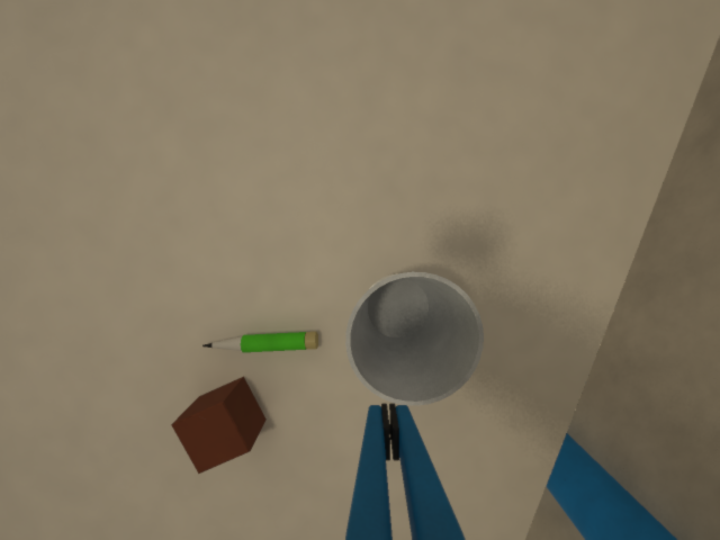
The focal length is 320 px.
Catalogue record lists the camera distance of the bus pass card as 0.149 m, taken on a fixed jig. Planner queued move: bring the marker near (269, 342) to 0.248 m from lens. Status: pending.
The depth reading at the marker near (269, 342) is 0.287 m.
